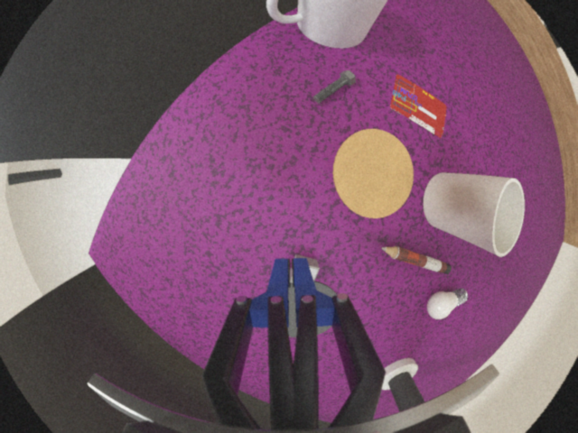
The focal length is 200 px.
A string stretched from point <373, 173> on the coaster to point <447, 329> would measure 36 centimeters.
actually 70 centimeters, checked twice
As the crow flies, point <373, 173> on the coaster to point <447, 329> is 70 centimeters.
